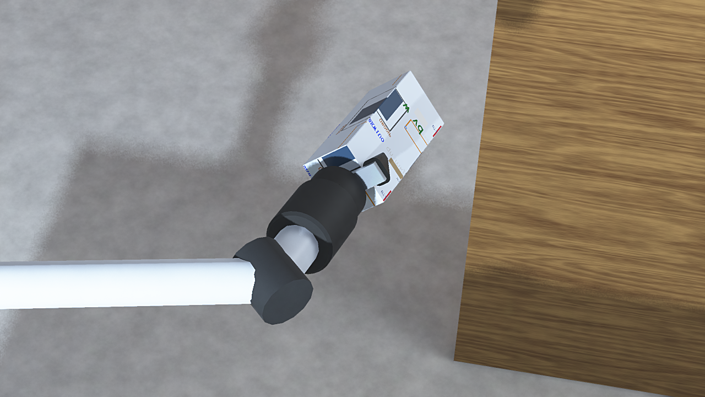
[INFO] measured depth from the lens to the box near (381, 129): 1.75 m
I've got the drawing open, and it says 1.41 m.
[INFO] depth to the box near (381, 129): 1.41 m
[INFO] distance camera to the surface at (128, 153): 2.77 m
